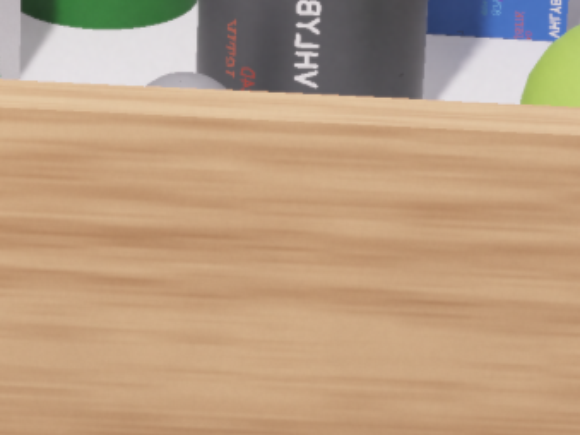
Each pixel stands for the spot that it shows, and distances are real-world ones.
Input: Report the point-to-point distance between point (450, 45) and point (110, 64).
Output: 0.13 m
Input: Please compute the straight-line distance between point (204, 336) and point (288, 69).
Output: 0.42 m
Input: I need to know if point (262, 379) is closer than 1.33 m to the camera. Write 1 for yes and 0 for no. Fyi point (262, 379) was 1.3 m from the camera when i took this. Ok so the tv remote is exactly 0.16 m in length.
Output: 1
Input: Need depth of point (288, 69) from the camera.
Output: 1.68 m
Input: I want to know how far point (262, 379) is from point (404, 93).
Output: 0.42 m
